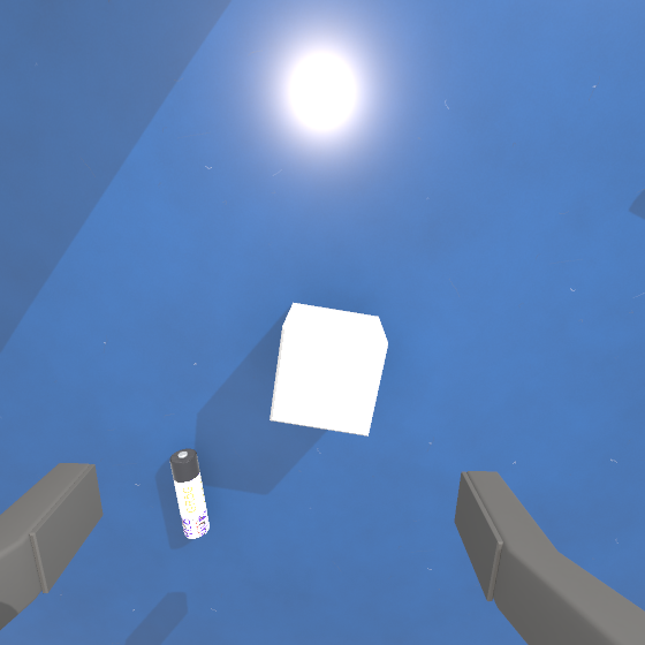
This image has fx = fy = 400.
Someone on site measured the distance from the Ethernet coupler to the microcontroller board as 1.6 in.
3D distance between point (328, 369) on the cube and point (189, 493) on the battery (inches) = 4.7
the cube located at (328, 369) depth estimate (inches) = 6.5
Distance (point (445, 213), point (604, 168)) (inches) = 2.8
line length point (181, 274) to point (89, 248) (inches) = 1.8
